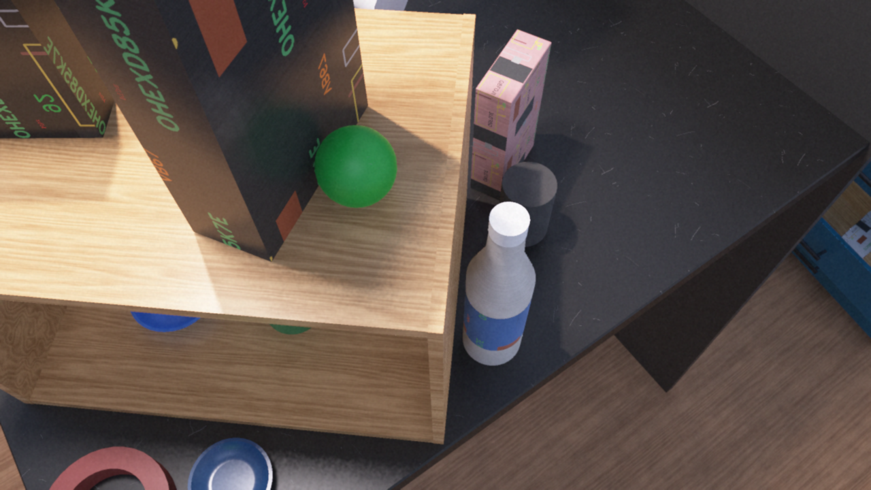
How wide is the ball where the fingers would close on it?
Approx. 5.2 cm
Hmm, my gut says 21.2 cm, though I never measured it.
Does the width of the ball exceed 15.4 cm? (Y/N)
N
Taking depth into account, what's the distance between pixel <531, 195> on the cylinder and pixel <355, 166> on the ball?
Approx. 31.2 cm
